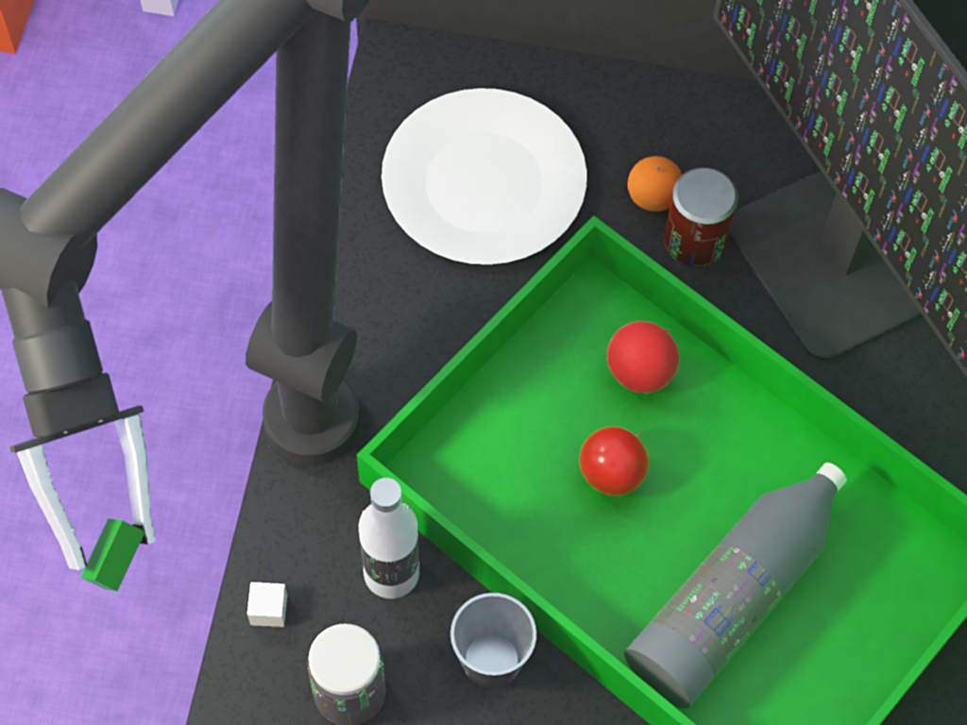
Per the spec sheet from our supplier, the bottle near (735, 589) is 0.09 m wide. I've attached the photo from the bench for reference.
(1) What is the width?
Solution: 0.09 m
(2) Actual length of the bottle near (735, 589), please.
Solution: 0.33 m
